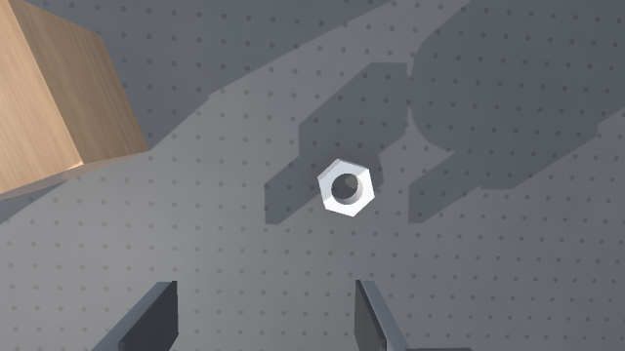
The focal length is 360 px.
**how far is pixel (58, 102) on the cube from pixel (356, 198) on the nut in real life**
13.3 cm

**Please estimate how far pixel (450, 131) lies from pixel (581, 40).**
8.4 cm

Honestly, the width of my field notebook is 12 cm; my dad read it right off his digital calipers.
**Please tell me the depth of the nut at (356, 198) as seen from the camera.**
18.7 cm

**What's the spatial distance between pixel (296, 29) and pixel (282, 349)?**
17.7 cm

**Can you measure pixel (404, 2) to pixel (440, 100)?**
5.4 cm

